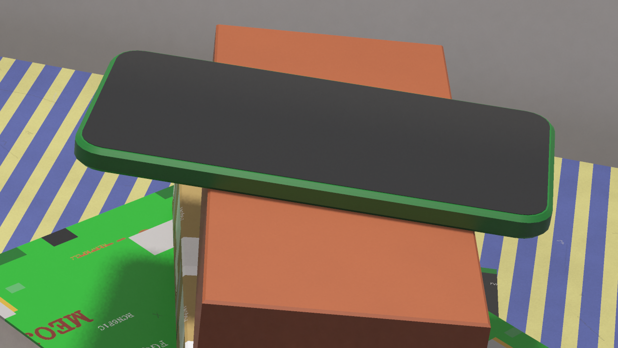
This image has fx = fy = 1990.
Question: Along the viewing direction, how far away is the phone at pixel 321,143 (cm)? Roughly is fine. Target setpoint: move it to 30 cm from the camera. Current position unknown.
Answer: 62

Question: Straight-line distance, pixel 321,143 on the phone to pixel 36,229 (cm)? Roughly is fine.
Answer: 27

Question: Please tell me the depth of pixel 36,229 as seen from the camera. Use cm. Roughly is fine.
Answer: 86

